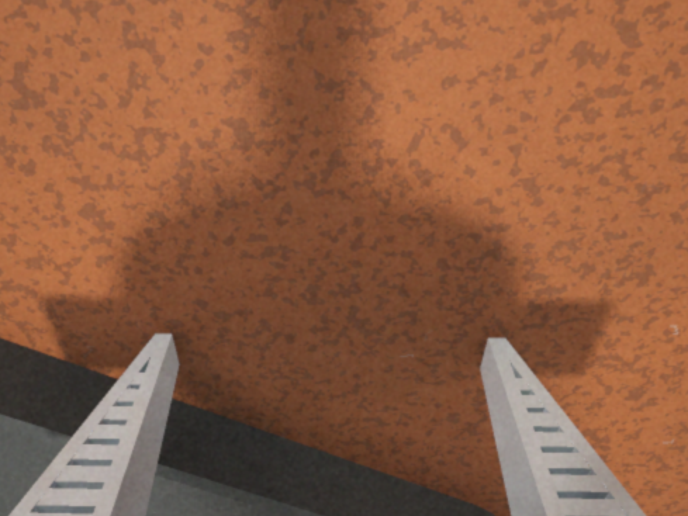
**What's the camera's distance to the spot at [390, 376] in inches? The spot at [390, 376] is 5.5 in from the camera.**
5.5 in.

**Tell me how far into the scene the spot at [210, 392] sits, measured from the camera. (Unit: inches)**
5.6 in.

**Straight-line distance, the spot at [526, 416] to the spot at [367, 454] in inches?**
2.4 in.

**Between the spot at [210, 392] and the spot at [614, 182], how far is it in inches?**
4 in.

